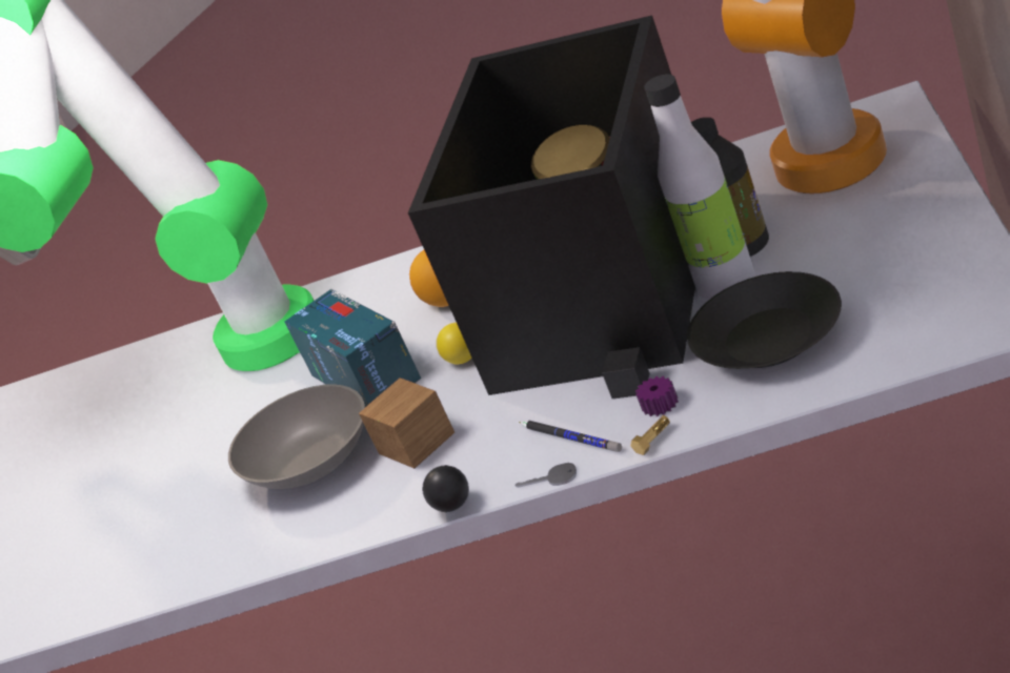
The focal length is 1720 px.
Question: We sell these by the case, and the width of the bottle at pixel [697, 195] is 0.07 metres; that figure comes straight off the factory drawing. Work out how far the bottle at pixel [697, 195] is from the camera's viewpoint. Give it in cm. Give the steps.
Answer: Actual size = 7.0 cm (as stated)
Edges: (664, 194), (723, 174)
Size in pixels = √((723 - 664)² + (194 - 174)²) = 62 px
Distance from the camera = focal length · actual size / size in pixels = 1720 · 7.0 / 62 = 194.2 cm
